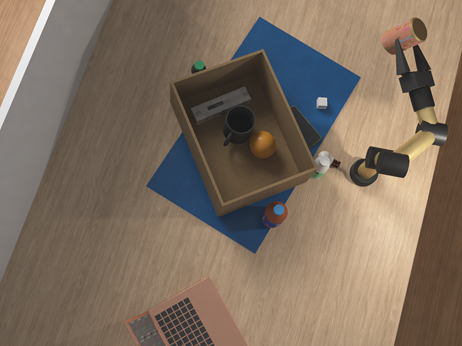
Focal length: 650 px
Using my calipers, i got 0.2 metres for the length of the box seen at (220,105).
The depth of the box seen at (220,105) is 2.1 metres.
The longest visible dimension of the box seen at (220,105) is 0.2 metres.
